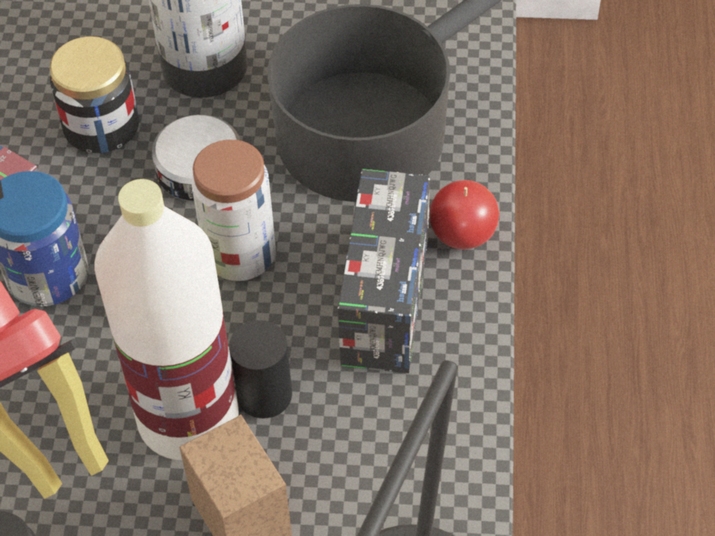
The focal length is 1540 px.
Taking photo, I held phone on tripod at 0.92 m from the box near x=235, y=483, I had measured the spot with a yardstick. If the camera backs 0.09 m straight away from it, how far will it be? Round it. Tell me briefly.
It works out to 1.01 m.
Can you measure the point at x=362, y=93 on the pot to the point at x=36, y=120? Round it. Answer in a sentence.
The point at x=362, y=93 on the pot and the point at x=36, y=120 are 0.25 m apart.
